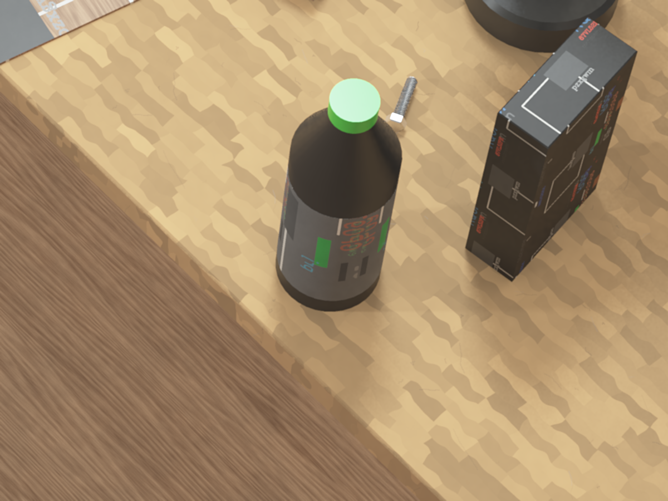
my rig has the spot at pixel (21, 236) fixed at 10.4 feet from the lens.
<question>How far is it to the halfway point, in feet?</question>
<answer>5.2 feet</answer>
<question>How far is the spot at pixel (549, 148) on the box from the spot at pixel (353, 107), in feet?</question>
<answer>0.5 feet</answer>
